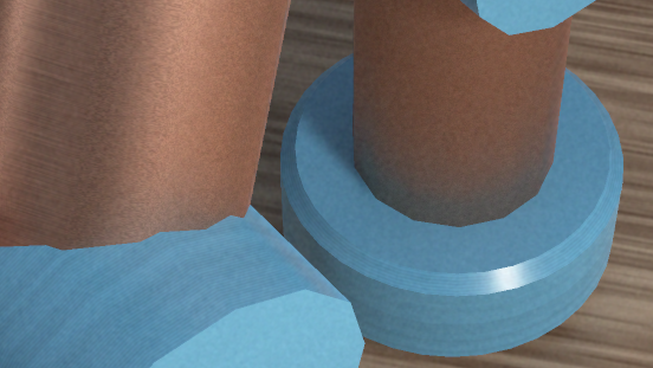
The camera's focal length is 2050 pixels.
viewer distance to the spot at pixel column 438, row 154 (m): 0.497
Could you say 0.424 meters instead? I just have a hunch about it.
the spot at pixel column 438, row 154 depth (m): 0.497
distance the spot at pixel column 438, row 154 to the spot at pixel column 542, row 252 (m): 0.04
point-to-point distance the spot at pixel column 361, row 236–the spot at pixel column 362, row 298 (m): 0.017
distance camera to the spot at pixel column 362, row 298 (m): 0.522
